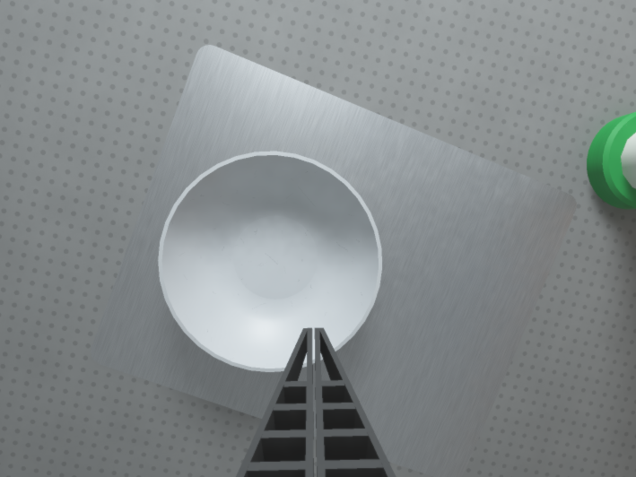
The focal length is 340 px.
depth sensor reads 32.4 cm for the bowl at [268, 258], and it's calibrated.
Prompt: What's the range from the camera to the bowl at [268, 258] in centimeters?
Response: 32.4

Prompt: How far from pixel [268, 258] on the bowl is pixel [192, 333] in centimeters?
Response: 9.2

